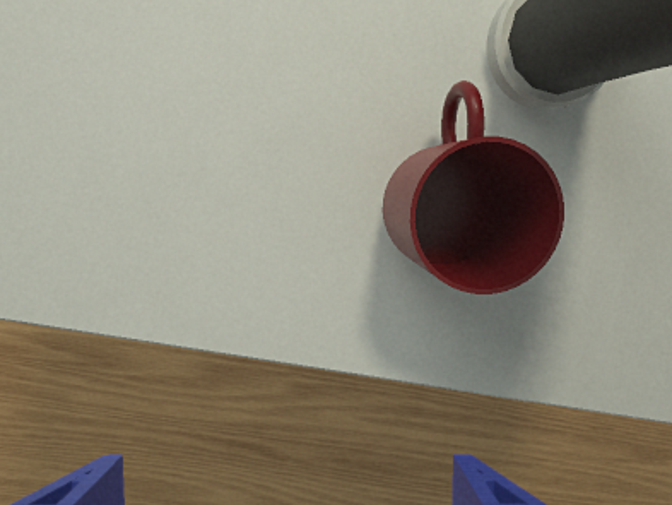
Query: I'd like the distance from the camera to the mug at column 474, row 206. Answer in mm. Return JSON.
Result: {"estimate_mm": 409}
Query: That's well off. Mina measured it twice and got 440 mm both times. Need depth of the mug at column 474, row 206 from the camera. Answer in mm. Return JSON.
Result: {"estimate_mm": 440}
